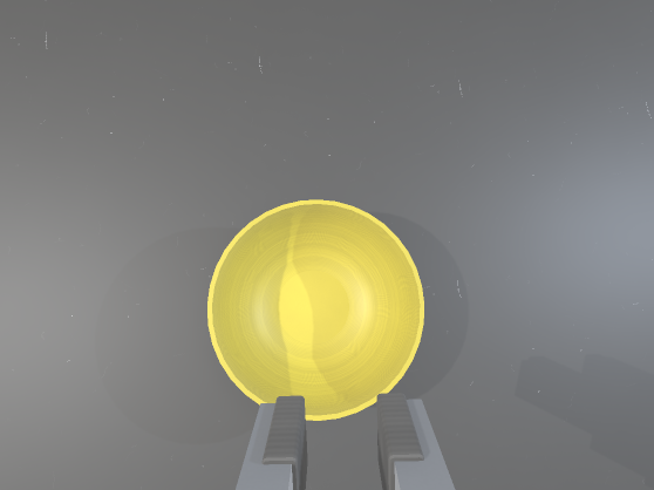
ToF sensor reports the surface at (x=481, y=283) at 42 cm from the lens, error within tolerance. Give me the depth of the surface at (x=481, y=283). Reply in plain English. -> That's 42 cm.
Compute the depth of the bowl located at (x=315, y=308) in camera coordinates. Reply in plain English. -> 39.6 cm from the camera.
